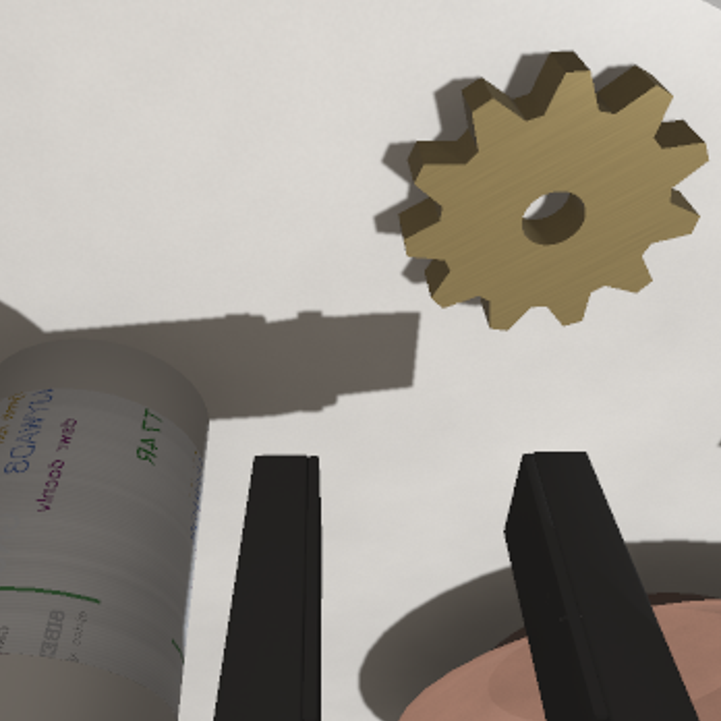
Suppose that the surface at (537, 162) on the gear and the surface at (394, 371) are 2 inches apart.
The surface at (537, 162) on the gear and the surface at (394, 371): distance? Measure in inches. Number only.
2
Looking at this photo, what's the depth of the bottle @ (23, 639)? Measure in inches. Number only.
3.4
